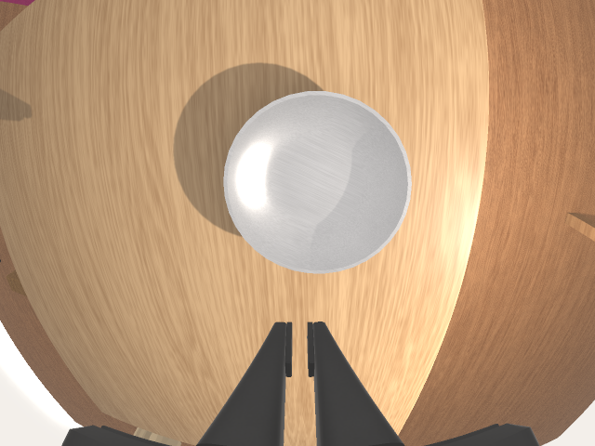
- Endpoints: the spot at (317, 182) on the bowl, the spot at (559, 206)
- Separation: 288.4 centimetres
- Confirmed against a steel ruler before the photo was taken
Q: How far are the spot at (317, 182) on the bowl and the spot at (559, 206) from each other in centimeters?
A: 288.4 centimetres
